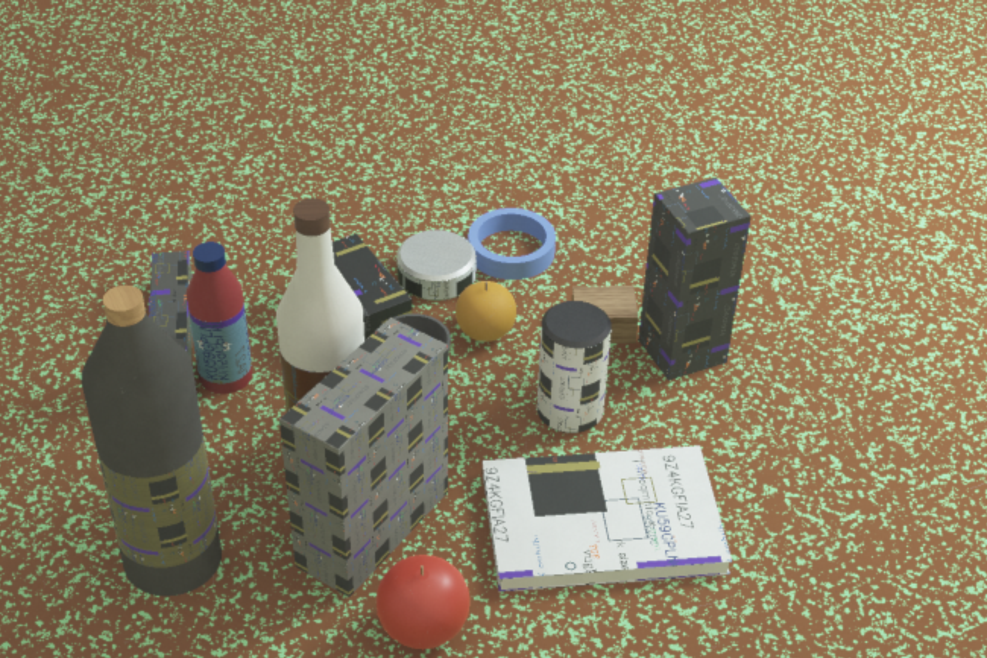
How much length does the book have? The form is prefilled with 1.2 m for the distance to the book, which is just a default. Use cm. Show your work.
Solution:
Distance from the camera ≈ 143.5 cm
Edge pixels: (491, 526), (717, 509)
Size in the image = √((717 - 491)² + (526 - 509)²) = 227 px
Focal length ≈ 1570 px
Real size = distance from the camera · size in the image / focal length = 143.5 · 227 / 1570 = 20.7 cm
